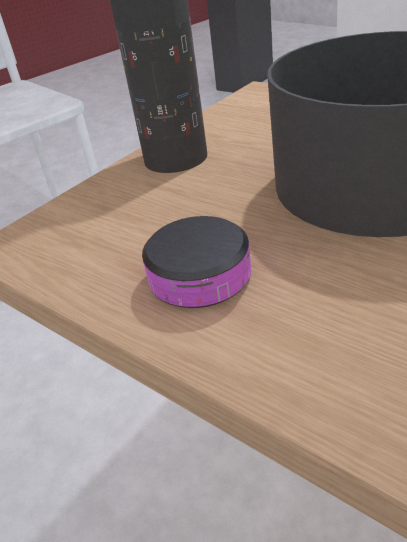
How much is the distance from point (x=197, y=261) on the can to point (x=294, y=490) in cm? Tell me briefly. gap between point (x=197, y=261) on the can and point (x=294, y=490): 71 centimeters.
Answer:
71 cm, as you mentioned.
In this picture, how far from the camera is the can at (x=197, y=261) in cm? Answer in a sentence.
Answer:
That's 38.1 cm.
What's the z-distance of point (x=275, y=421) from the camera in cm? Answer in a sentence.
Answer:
That's 30.4 cm.
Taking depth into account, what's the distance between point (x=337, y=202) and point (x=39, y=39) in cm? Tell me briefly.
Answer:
Straight line: 340.1 cm.
